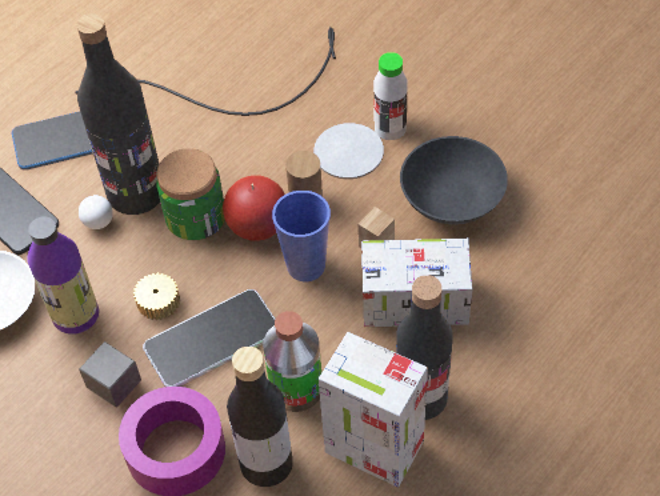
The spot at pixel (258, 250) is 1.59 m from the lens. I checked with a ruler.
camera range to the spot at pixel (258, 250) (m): 1.59
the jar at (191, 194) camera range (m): 1.52
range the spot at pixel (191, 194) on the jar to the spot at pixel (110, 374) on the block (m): 0.24
